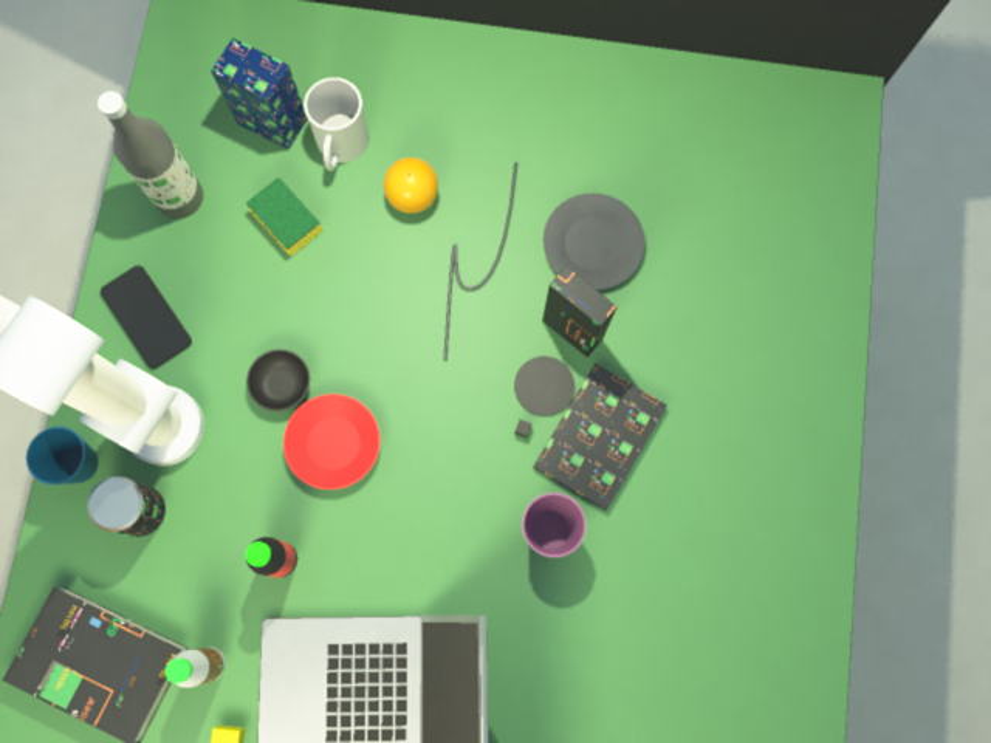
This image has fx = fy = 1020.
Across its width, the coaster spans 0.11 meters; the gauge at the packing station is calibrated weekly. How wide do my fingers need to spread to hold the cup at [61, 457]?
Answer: 0.11 meters.
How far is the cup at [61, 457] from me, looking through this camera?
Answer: 1.86 meters.
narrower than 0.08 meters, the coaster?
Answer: No.
